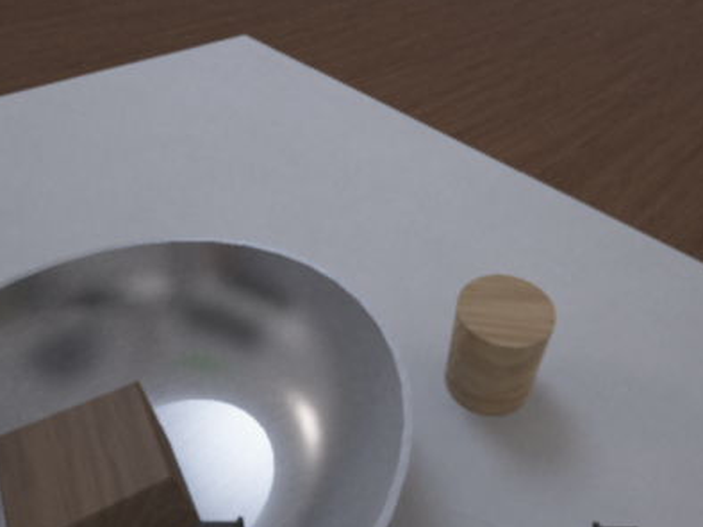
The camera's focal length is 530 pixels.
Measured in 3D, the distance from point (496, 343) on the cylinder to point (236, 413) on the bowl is 0.116 m.
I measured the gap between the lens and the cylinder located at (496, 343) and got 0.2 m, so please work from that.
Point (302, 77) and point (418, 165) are 0.172 m apart.
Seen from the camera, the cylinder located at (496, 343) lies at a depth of 0.2 m.
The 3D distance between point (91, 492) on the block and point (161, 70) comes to 0.426 m.
